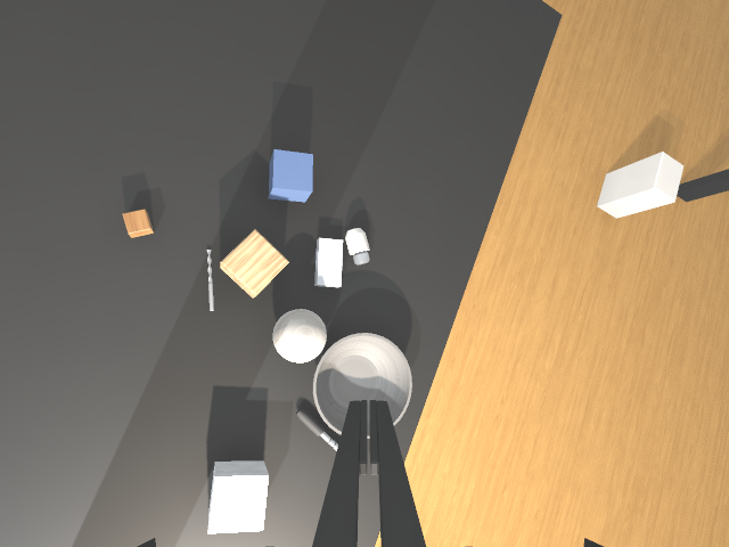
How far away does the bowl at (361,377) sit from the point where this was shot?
51.4cm
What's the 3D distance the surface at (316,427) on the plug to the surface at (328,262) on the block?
18.2cm
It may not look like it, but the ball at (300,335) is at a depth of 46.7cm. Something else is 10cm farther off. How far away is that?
56.7cm
